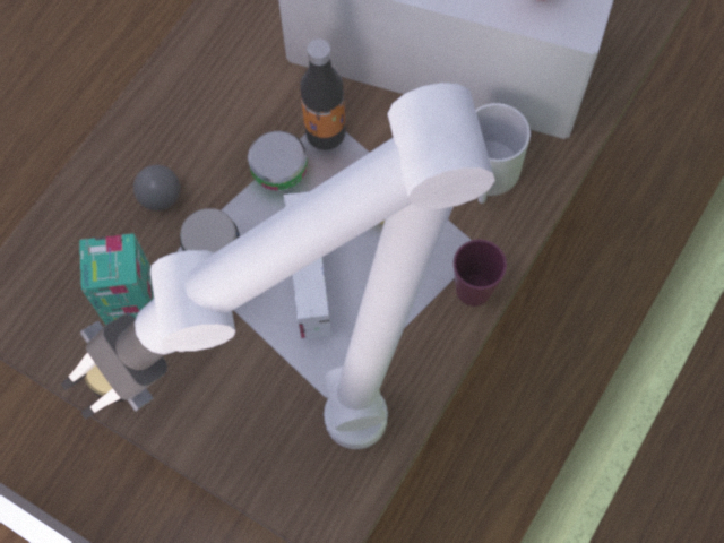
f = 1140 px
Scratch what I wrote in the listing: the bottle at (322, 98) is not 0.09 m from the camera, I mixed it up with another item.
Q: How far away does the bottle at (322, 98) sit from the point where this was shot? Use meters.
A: 1.56 m
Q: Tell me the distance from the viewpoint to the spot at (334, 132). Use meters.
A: 1.65 m
